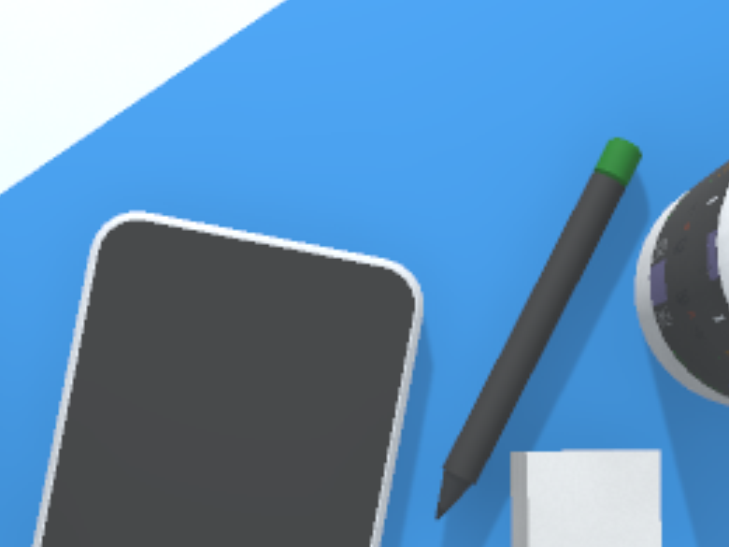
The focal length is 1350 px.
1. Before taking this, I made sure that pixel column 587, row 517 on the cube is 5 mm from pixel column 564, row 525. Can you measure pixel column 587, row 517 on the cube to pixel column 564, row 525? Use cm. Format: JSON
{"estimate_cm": 0.5}
